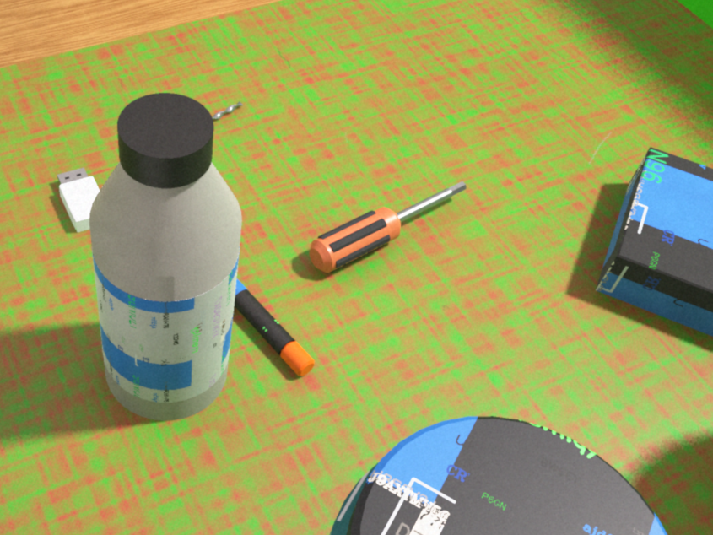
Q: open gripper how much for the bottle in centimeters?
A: 5
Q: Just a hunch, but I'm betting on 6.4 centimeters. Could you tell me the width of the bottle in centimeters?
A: 5
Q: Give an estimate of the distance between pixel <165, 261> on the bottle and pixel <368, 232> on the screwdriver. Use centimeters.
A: 15.4
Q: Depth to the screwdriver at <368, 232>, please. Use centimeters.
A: 41.7
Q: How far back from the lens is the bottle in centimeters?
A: 29.1
